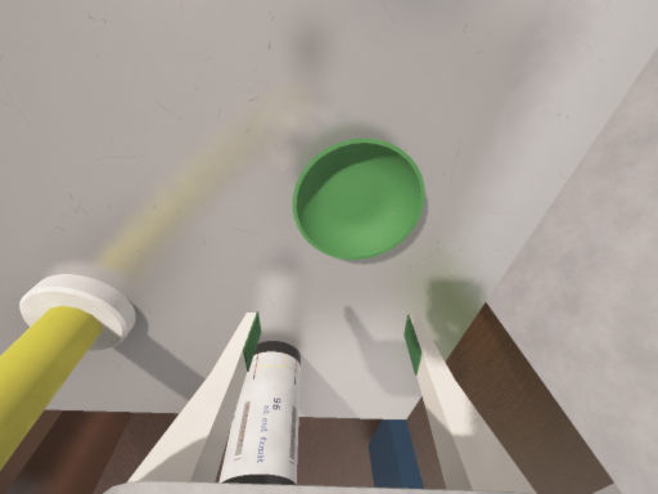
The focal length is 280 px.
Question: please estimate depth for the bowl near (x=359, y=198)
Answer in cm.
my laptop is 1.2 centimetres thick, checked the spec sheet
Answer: 22.9cm

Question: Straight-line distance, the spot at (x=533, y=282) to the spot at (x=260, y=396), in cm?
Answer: 64.9cm

